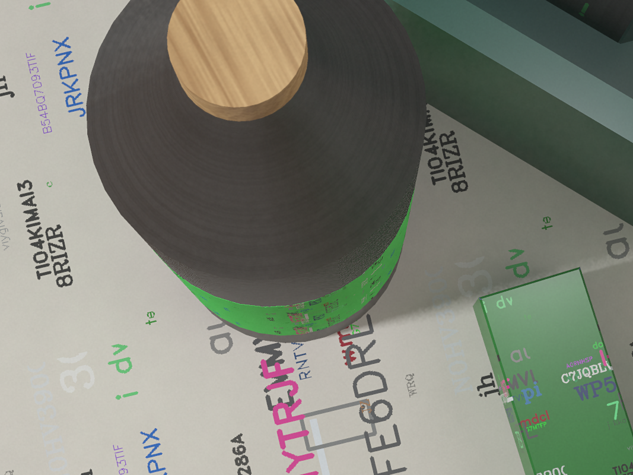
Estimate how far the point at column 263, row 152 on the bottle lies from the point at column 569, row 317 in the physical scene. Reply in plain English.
I get 261mm.

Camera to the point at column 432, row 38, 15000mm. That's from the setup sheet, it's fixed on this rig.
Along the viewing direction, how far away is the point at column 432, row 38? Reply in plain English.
I think there's been a mix-up: it looks like 609mm, not 15000mm.

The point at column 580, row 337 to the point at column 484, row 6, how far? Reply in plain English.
Just about 139mm.

